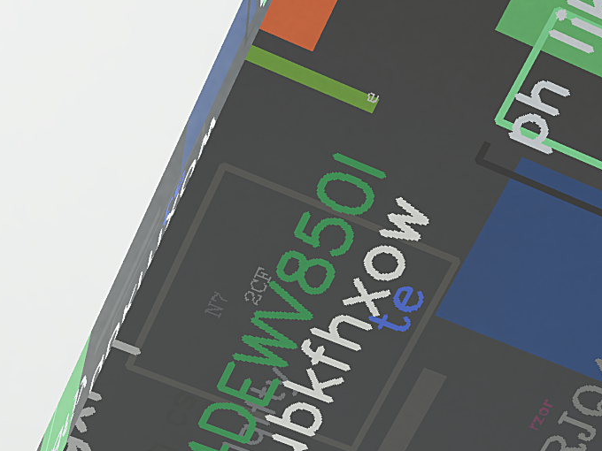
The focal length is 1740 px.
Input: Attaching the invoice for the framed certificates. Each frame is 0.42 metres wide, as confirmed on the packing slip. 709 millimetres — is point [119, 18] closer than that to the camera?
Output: yes
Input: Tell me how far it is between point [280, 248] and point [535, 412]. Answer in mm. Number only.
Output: 51
